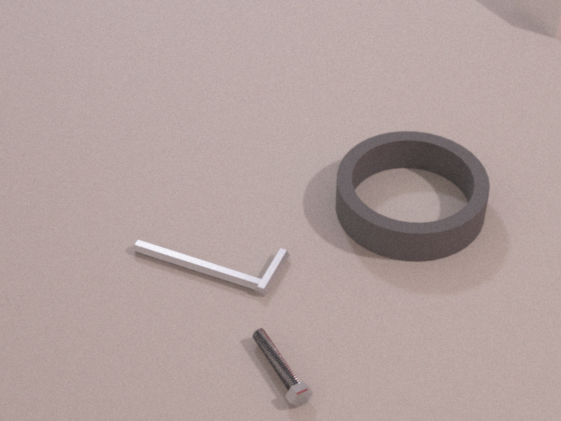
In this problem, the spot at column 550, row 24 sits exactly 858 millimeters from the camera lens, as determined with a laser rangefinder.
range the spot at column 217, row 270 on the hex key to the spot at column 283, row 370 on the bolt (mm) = 90
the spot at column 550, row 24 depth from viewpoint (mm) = 858
